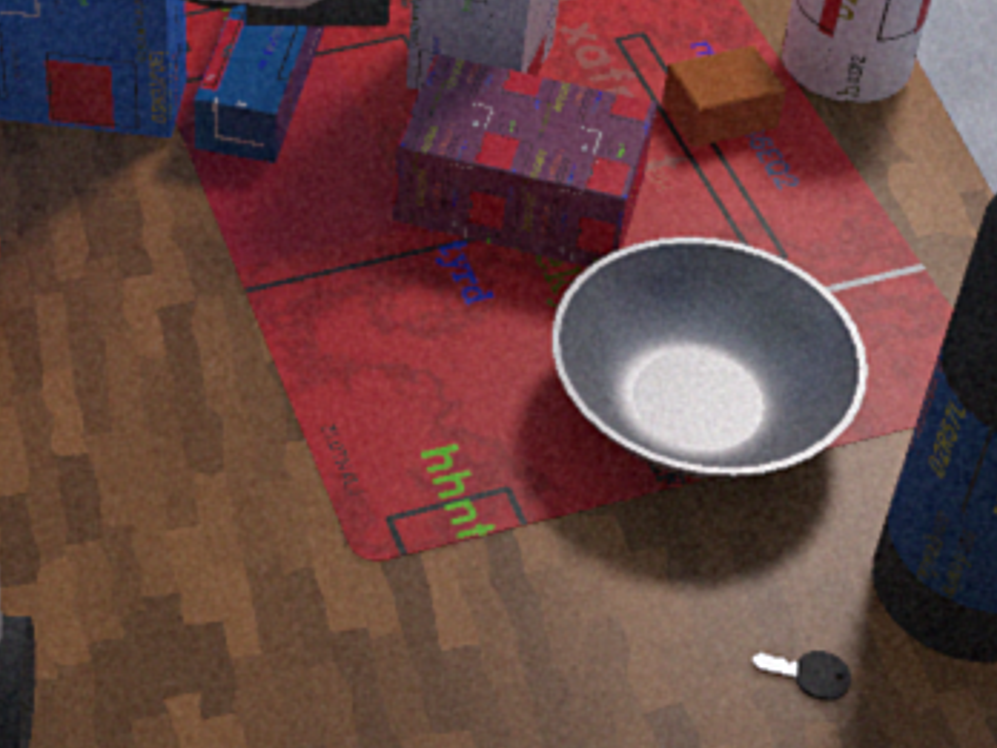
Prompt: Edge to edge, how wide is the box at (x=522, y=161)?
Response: Probably around 127 millimetres.

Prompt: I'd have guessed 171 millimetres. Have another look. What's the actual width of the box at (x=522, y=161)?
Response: I'd say 127 millimetres.

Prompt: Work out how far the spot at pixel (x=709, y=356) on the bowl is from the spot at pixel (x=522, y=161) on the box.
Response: Looks like 138 millimetres.

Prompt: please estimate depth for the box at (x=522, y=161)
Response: Roughly 1216 millimetres from the viewpoint.

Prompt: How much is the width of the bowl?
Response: Looks like 150 millimetres.

